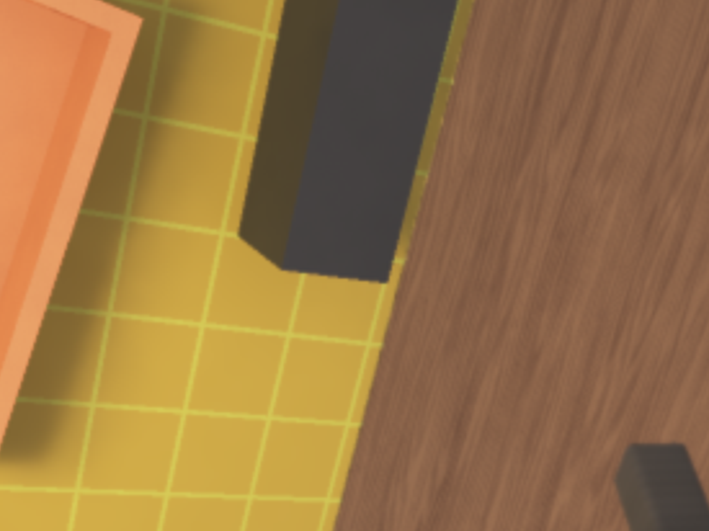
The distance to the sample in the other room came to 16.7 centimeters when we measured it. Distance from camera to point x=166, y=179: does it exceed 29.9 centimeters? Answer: yes
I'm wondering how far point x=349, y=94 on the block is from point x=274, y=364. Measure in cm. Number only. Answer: 12.4
